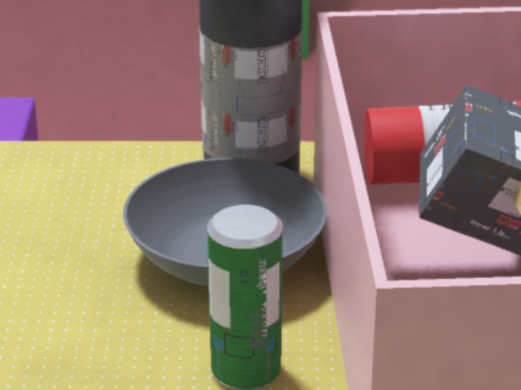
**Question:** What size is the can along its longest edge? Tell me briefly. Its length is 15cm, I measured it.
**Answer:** It's 15cm, as stated.

